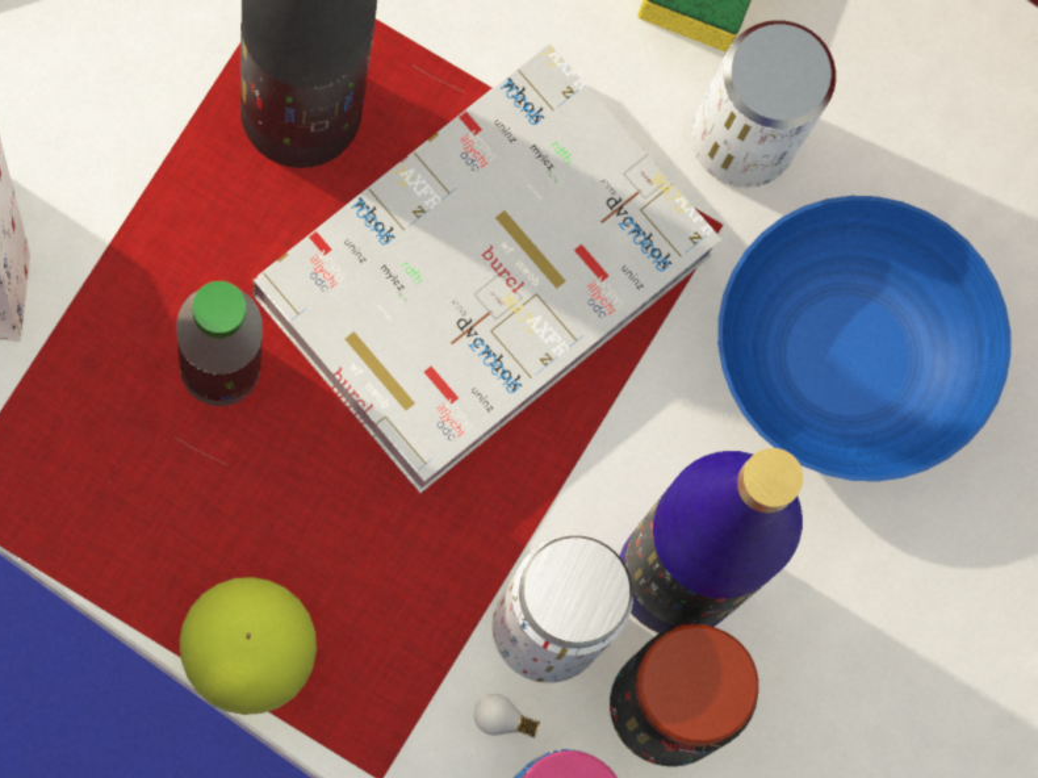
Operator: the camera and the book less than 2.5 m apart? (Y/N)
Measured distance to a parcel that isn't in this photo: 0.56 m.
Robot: Y
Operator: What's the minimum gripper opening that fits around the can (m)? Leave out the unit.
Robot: 0.06
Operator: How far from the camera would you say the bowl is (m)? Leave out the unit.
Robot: 1.73
